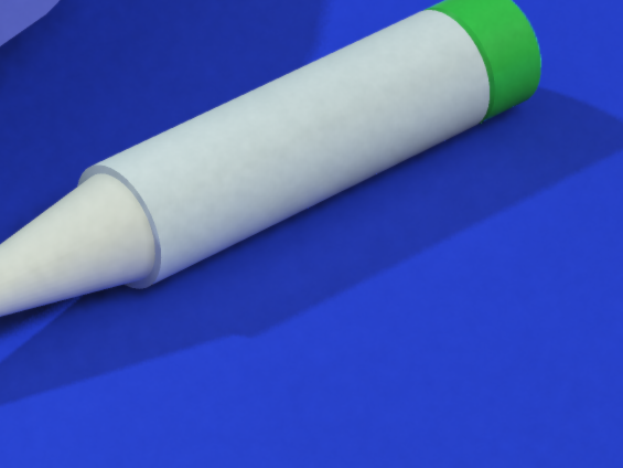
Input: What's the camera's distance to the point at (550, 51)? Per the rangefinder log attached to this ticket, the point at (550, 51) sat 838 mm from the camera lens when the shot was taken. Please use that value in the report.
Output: 838 mm
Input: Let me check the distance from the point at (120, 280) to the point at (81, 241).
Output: roughly 12 mm
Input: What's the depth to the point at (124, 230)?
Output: roughly 760 mm
